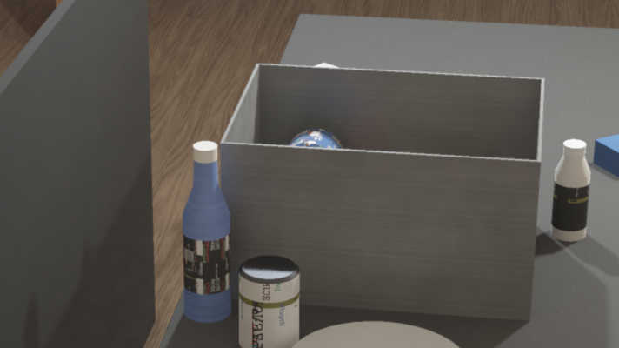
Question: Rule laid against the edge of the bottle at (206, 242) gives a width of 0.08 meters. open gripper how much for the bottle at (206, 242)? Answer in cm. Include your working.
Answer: Actual size = 8.0 cm (given)
No estimate is needed, so the answer is 8.0 cm.
